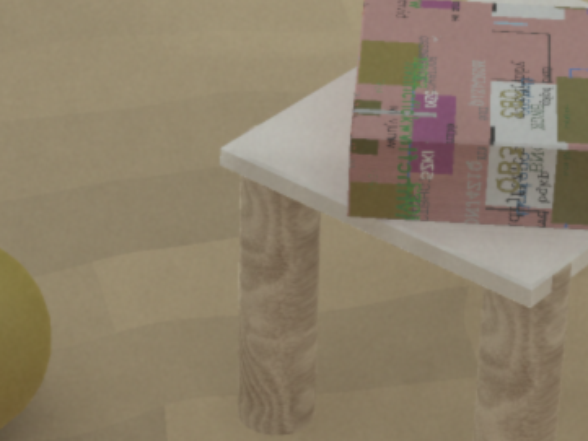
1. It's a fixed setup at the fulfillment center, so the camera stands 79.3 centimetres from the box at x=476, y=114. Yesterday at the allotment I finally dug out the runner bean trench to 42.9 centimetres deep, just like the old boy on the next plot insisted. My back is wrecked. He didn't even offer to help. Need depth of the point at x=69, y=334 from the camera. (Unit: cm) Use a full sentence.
The point at x=69, y=334 is at a depth of 92.5 centimetres.
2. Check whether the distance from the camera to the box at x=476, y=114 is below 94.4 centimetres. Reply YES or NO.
YES
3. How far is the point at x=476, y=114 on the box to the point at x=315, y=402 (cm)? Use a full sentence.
The segment joining the point at x=476, y=114 on the box and the point at x=315, y=402 has a length of 13.7 centimetres.
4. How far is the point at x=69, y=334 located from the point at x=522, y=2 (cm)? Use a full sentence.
Taking depth into account, the point at x=69, y=334 and the point at x=522, y=2 are 18.9 centimetres apart.
